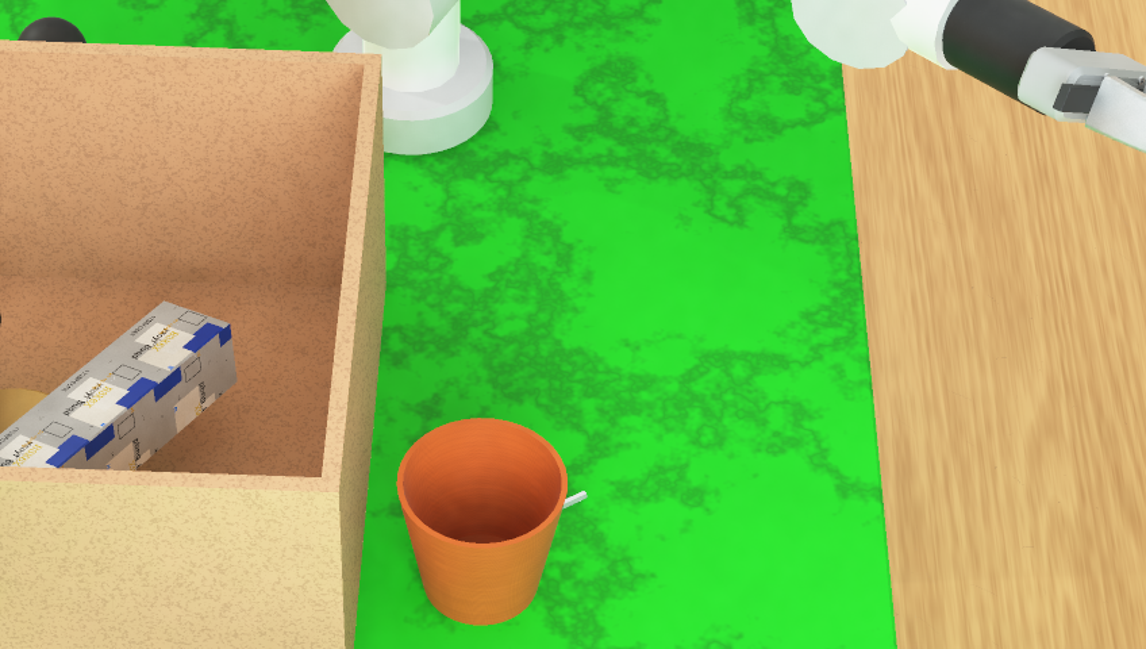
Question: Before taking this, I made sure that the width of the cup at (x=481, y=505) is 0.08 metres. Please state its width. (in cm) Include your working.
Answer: Actual size ≈ 8.0 cm (your figure)
No estimate is needed, so the answer is 8.0 cm.
